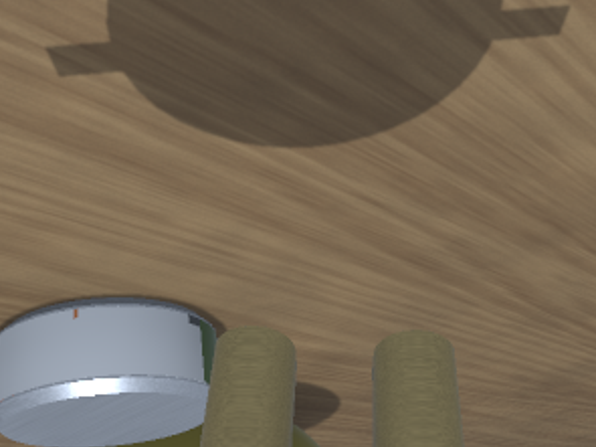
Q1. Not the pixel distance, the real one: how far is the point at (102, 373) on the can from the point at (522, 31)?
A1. 17 cm

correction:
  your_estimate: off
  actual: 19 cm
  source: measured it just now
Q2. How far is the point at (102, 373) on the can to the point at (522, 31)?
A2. 19 cm

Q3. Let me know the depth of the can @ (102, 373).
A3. 29 cm

